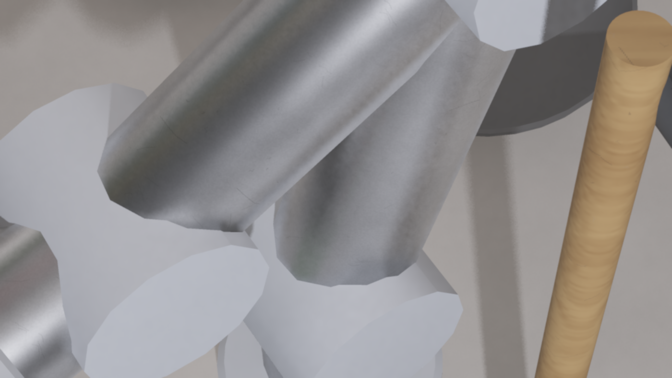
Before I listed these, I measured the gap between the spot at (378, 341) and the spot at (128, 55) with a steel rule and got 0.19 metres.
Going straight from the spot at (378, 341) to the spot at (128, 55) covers 0.19 metres.
